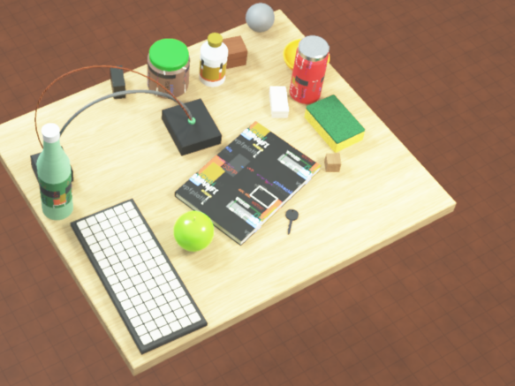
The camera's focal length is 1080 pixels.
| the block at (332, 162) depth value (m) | 2.1 |
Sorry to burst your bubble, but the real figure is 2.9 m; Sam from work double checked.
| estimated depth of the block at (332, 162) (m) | 2.9 |
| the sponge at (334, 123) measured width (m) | 0.1 |
